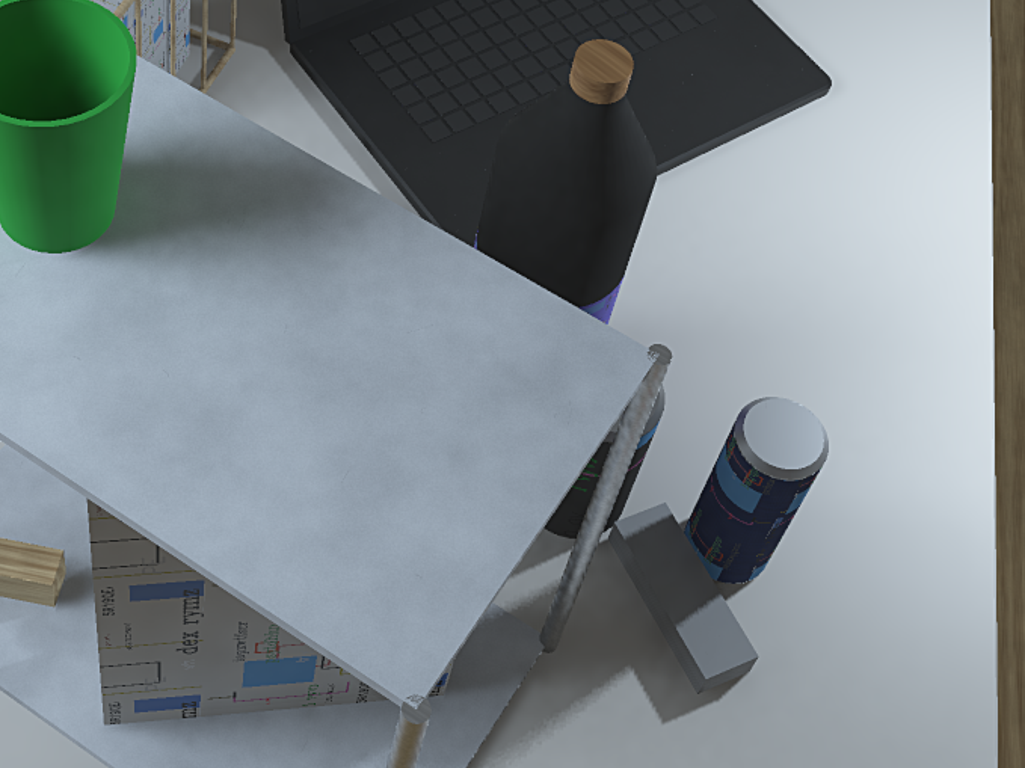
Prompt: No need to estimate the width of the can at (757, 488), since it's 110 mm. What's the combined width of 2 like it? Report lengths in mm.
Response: 220 mm

